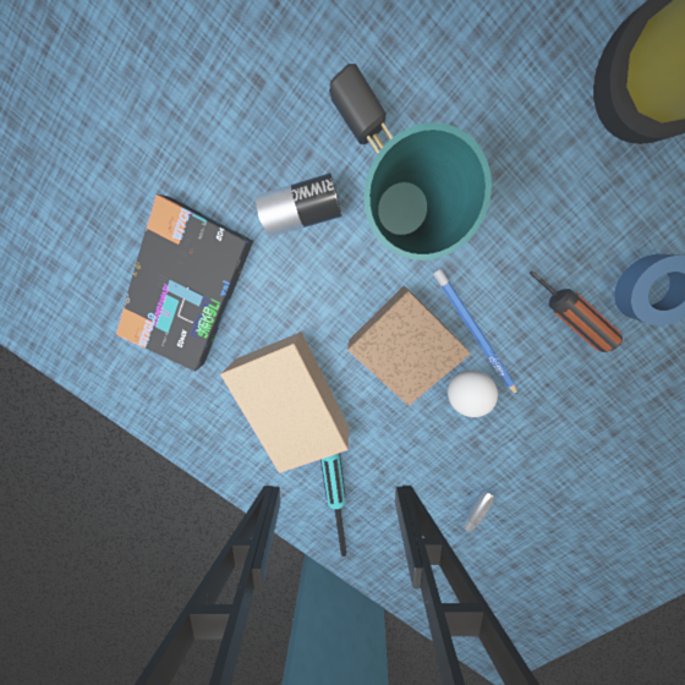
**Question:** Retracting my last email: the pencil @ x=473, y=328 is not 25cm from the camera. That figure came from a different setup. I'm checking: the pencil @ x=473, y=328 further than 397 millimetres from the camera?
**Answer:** No

